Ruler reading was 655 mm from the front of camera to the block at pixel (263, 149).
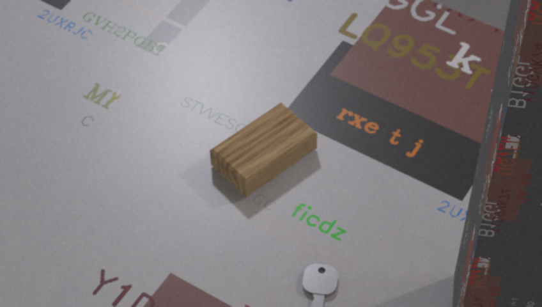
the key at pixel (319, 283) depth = 616 mm
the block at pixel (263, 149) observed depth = 655 mm
